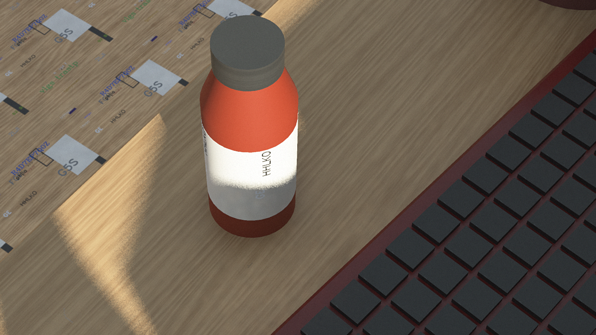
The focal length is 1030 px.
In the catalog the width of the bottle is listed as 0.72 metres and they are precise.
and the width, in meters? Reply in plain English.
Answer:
Roughly 0.041 metres. The 0.72 metres figure must have the wrong number or unit.
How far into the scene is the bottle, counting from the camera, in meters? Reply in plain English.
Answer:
Maybe 0.423 metres.
